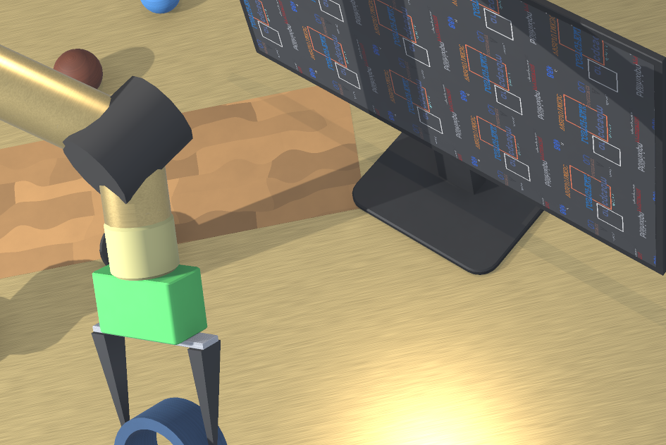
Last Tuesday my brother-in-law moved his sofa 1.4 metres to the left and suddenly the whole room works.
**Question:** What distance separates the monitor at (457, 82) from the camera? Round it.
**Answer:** Roughly 1.8 metres.

